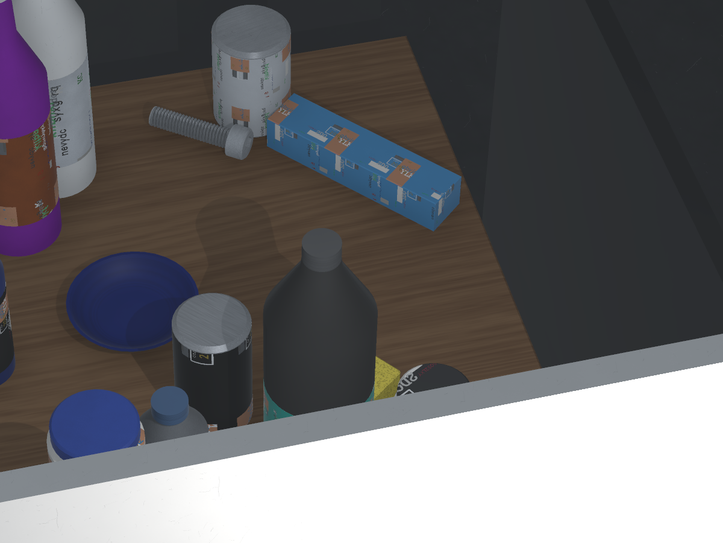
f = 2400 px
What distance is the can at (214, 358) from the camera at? about 1.96 m
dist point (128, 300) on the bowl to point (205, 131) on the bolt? about 0.21 m
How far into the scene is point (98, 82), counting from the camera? about 2.51 m
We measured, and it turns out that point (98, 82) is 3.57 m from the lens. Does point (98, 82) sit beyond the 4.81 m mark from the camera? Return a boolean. false
